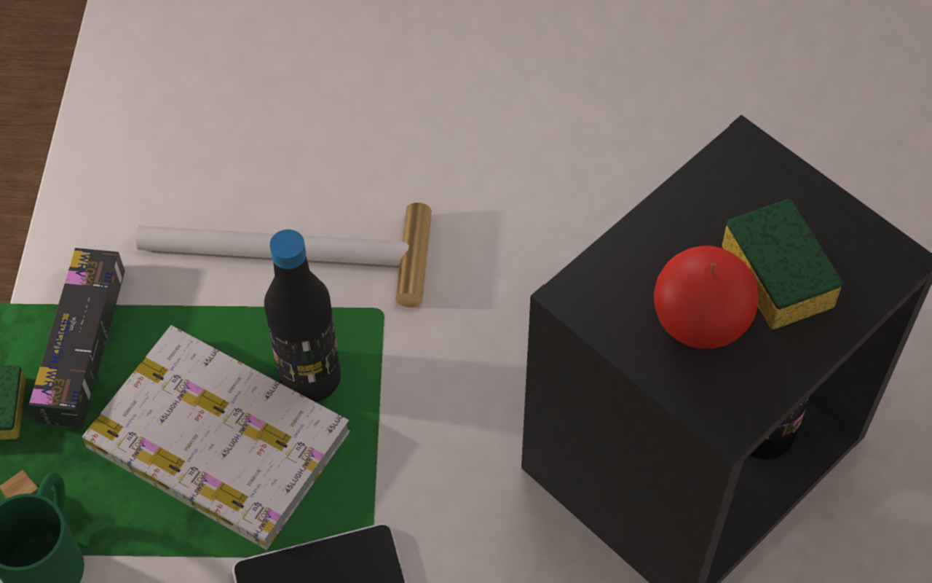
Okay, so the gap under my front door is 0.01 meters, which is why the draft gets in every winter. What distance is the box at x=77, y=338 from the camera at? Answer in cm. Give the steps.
Physical size ≈ 18.4 cm
Opposite edges: (53, 424), (100, 250)
Size in the image = sqrt((100 - 53)^2 + (424 - 250)^2) = 180 px
Focal length ≈ 1630 px
Depth = focal length * physical size / size in the image = 1630 * 18.4 / 180 = 166.6 cm
